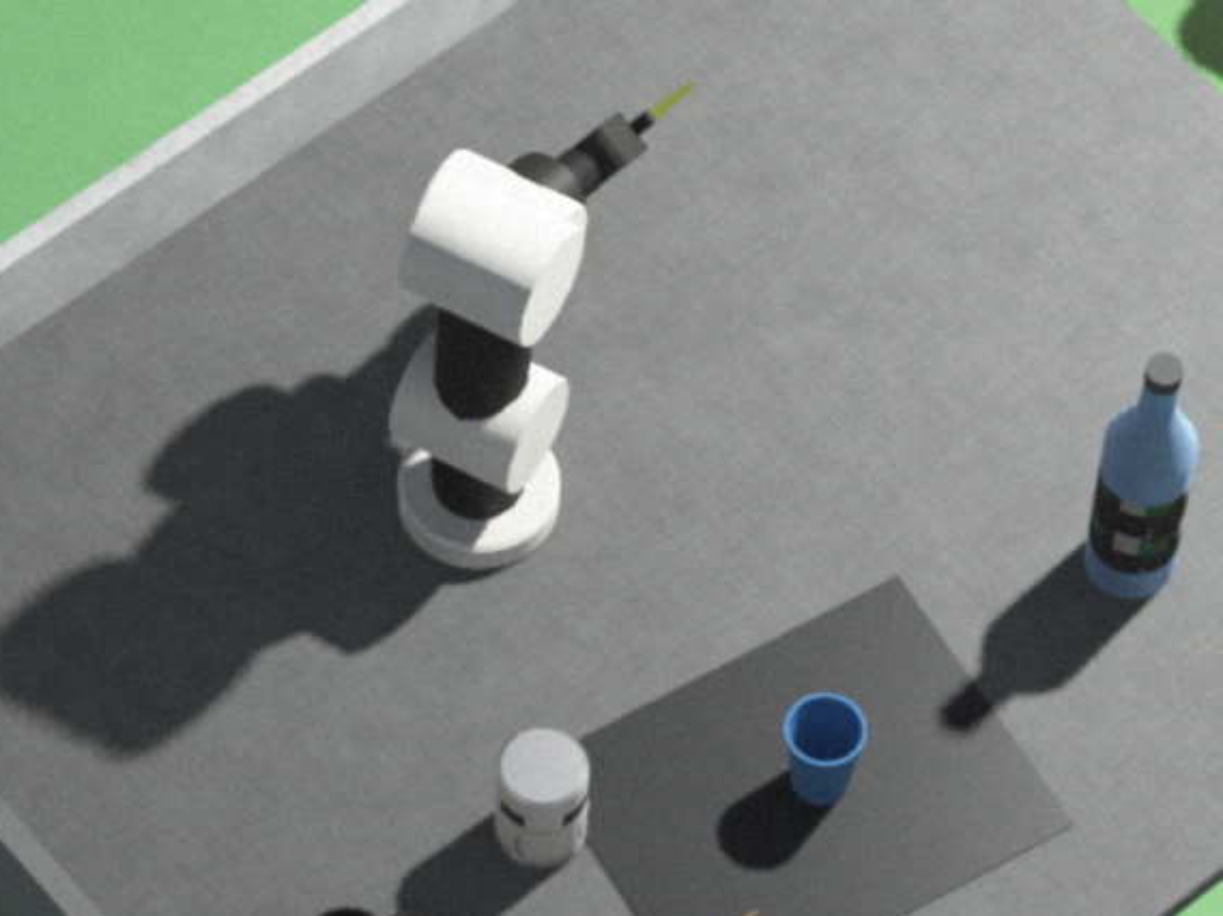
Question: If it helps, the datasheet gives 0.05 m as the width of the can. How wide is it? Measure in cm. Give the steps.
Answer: Actual span = 5.0 cm (from the question)
So the width is 5.0 cm.
